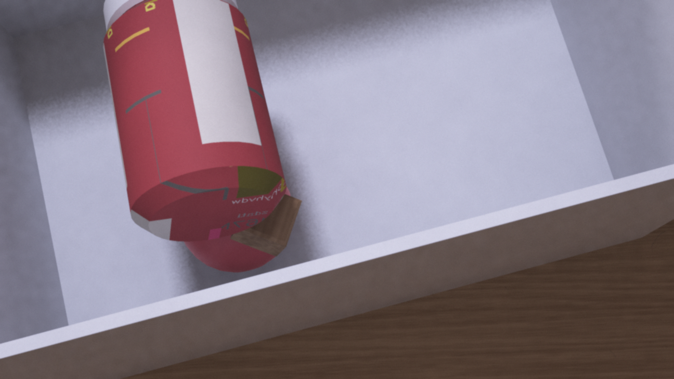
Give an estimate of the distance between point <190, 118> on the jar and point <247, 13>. 0.172 metres.
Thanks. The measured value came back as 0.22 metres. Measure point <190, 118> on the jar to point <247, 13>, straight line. 0.22 metres.
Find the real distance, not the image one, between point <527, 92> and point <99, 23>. 0.303 metres.
